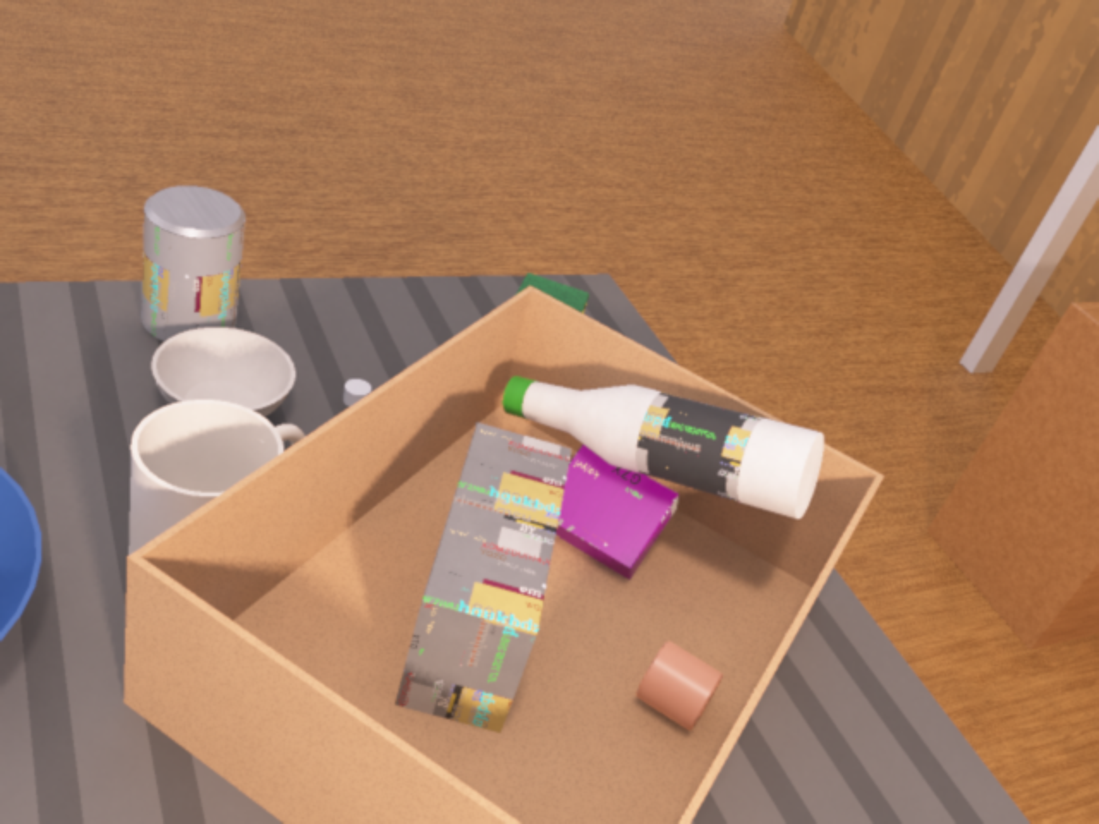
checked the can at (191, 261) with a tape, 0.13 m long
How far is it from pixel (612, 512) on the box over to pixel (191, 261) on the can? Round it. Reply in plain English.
The segment joining pixel (612, 512) on the box and pixel (191, 261) on the can has a length of 0.43 m.

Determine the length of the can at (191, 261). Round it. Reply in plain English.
The true length of the can at (191, 261), not its pixel size, is 0.13 m.

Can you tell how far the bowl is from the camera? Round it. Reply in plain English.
In camera coordinates, the bowl has a depth of 1.01 m.

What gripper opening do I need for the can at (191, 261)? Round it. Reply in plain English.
The width across the can at (191, 261) works out to 0.08 m.

